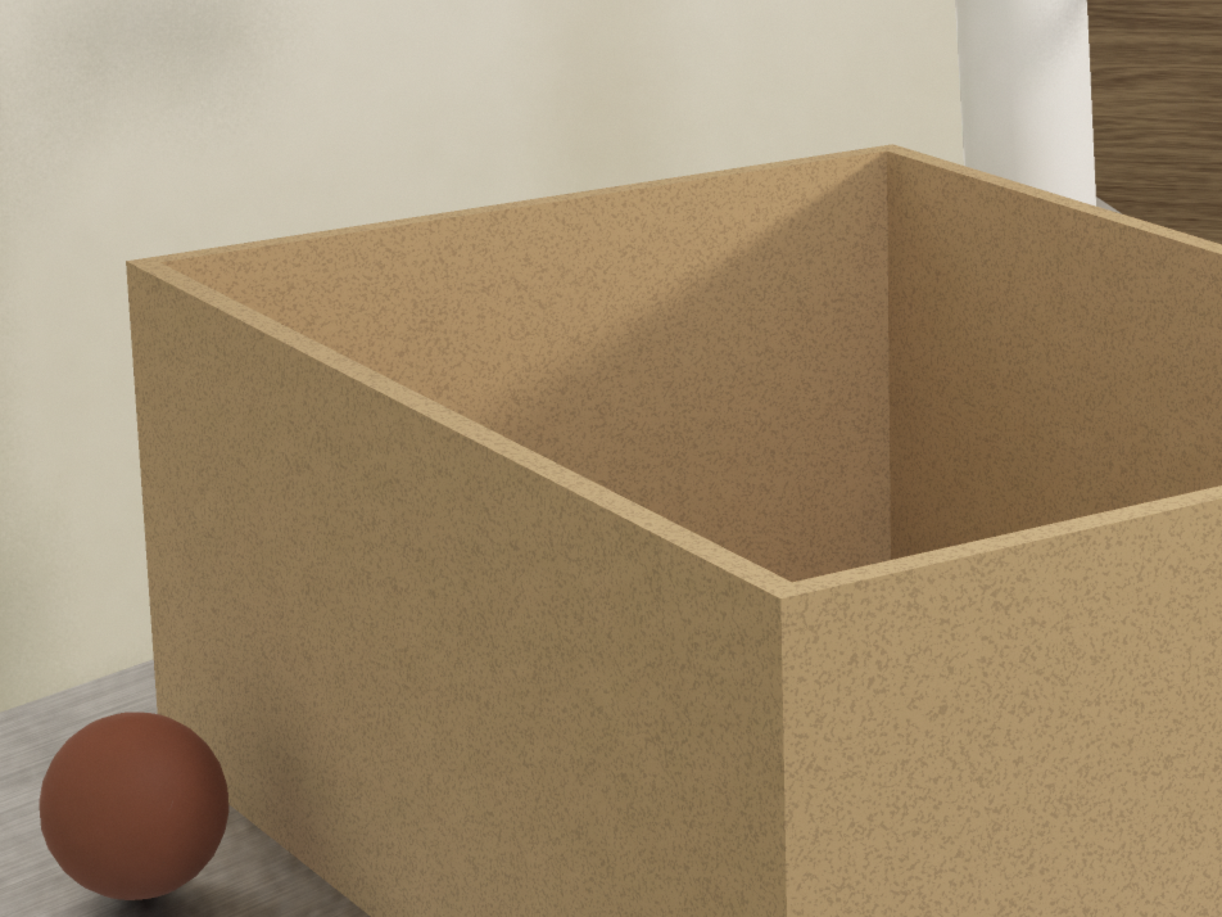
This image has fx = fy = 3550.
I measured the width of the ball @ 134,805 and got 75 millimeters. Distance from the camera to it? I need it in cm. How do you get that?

True span = 7.5 cm (your figure)
Opposite edges: (56, 857), (212, 753)
Span in pixels = √((212 - 56)² + (857 - 753)²) = 187 px
Depth = focal length · true span / span in pixels = 3550 · 7.5 / 187 = 142.4 cm
